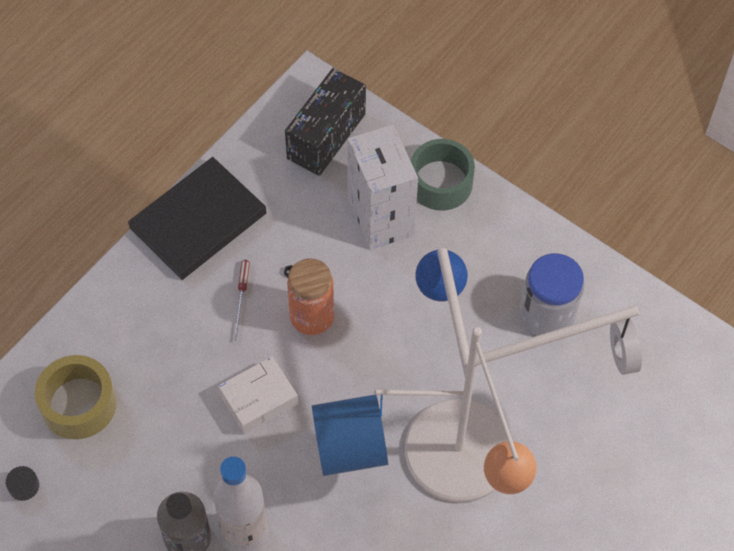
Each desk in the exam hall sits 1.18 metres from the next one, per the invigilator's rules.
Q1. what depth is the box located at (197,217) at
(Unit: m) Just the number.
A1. 2.25

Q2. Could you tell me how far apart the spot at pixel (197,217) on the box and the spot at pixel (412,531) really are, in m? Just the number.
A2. 0.55

